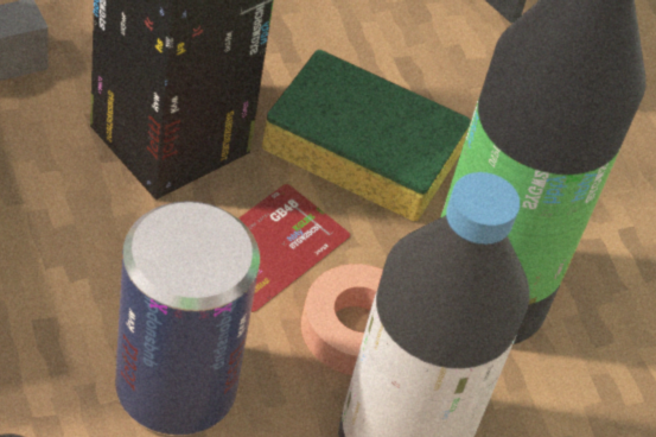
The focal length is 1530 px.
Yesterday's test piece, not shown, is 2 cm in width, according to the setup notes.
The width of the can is 6 cm.
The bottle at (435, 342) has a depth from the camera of 70 cm.
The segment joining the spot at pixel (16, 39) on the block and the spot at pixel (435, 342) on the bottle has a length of 37 cm.
